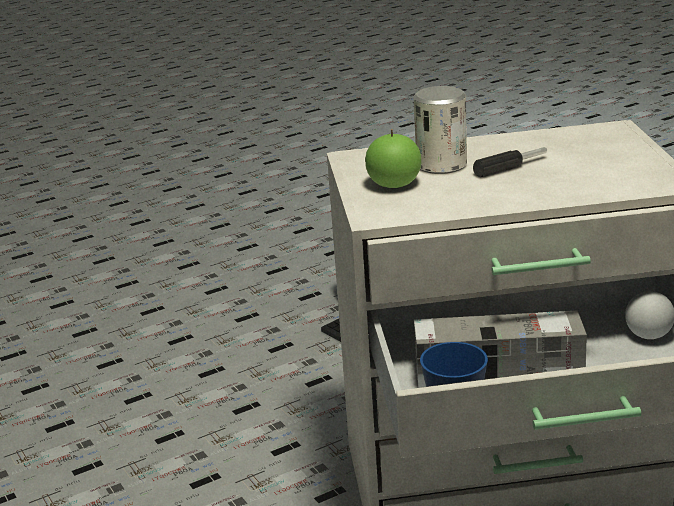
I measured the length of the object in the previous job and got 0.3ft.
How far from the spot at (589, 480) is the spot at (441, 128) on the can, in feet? ~1.9ft
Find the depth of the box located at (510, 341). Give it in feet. ~4.8ft
